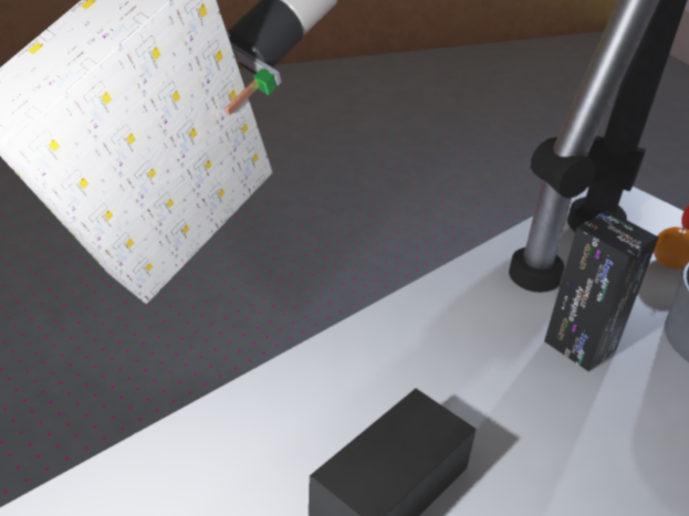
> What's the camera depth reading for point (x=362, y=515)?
710 mm.
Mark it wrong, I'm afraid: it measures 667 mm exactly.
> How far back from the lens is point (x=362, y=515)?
667 mm.
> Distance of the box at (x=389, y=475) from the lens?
703 mm.
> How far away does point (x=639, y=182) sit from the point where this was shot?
2834 mm.
